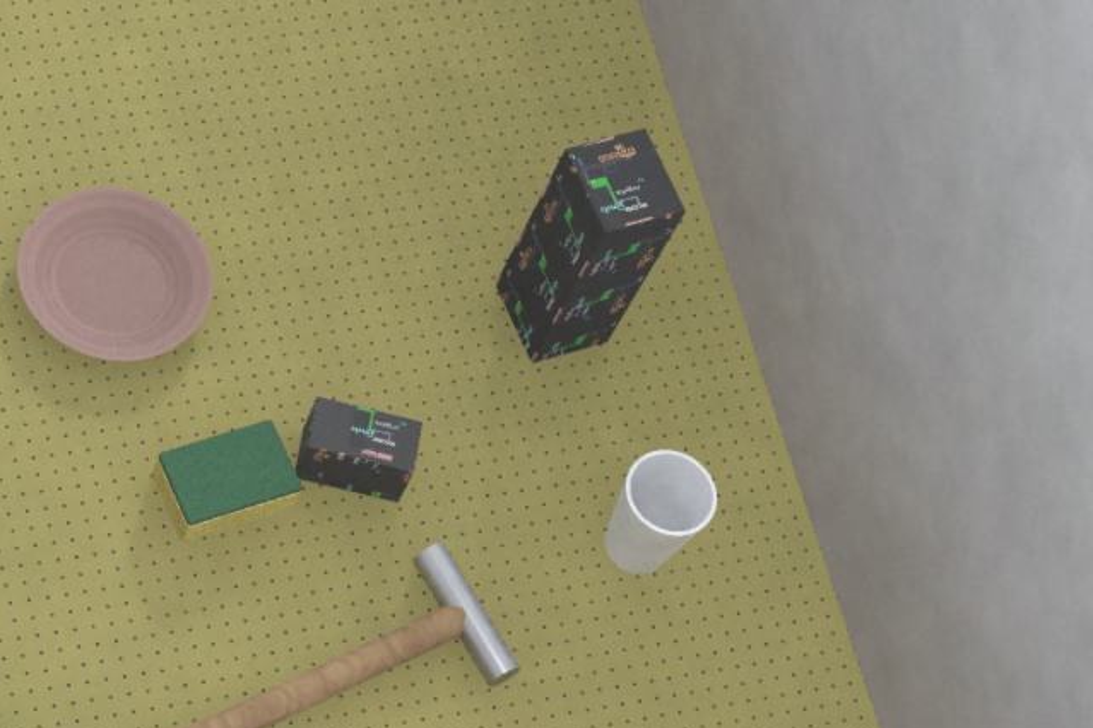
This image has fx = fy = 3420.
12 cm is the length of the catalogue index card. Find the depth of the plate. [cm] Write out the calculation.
Real size ≈ 14.6 cm
Opposite edges: (17, 274), (211, 274)
Apparent size = 211 - 17 = 194 px
Distance from the camera = focal length × real size / apparent size = 3420 × 14.6 / 194 = 257.4 cm
